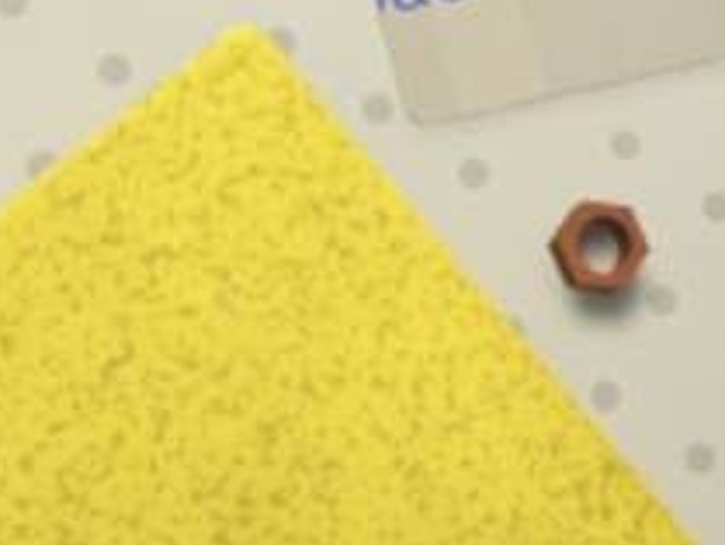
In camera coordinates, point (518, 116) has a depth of 20.7 cm.
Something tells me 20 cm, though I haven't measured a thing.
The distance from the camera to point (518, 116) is 20.7 cm.
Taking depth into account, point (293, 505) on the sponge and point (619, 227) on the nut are 7.2 cm apart.
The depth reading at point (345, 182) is 16.8 cm.
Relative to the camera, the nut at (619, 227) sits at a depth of 20.2 cm.
